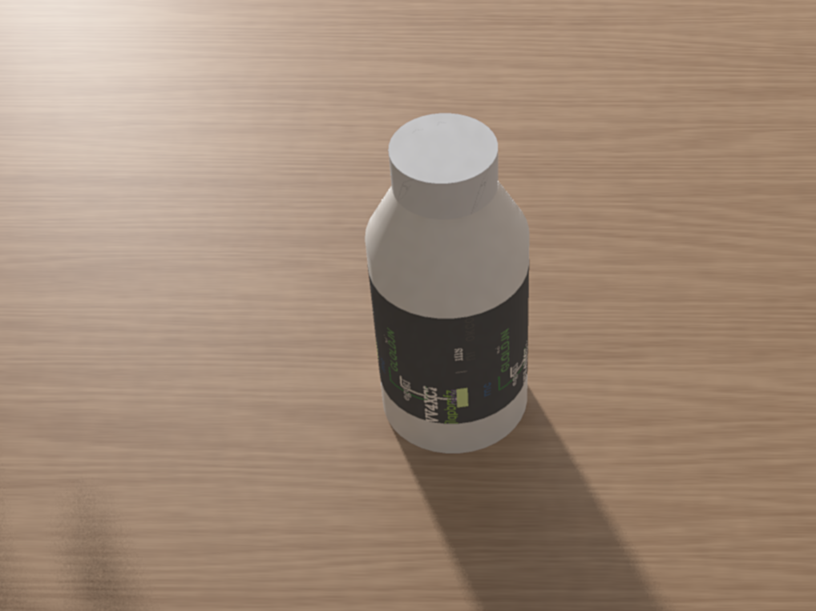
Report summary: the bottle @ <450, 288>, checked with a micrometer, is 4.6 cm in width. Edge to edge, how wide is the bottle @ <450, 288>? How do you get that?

Actual span ≈ 4.6 cm (from the question)
Answer: 4.6 cm
